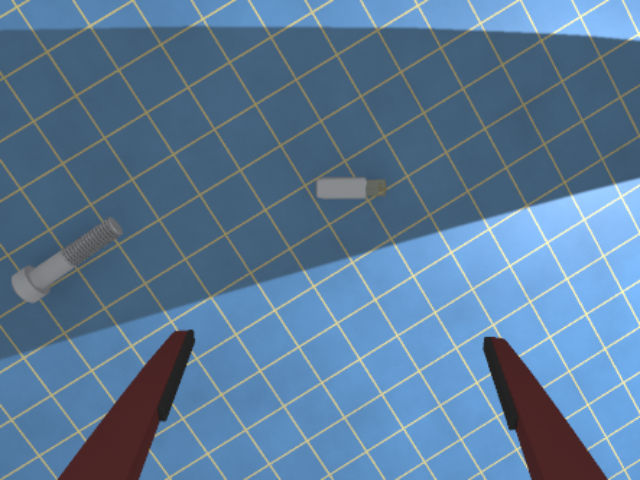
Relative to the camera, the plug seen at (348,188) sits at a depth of 17.5 in.
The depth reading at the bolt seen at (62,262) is 16.9 in.
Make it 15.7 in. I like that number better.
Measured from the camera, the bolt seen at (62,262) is 16.9 in away.
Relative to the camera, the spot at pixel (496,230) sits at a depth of 18.7 in.
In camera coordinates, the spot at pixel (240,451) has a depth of 19.3 in.
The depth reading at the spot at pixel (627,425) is 20.4 in.
